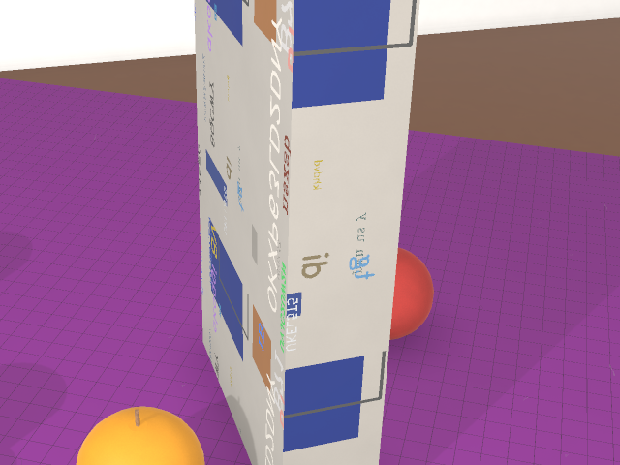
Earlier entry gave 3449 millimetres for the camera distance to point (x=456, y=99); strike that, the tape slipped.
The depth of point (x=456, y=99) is 3210 millimetres.
